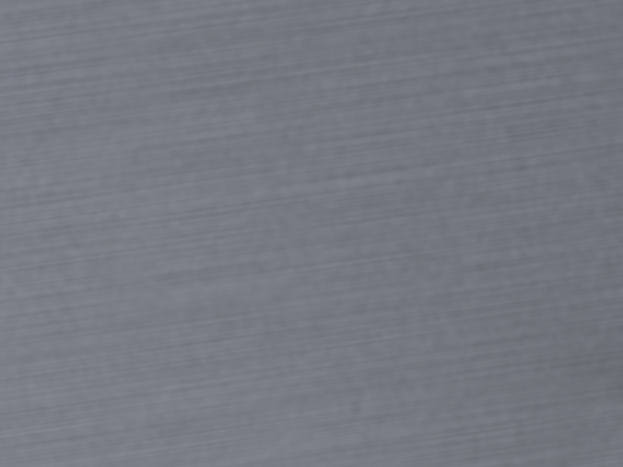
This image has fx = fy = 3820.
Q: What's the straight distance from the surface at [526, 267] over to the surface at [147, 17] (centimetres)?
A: 13.1 cm
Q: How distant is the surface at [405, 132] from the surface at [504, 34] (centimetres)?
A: 3.4 cm
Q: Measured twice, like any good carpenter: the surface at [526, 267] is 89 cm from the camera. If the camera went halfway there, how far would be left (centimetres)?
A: 44.5 cm
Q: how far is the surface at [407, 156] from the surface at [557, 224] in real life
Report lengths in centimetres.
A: 4.9 cm
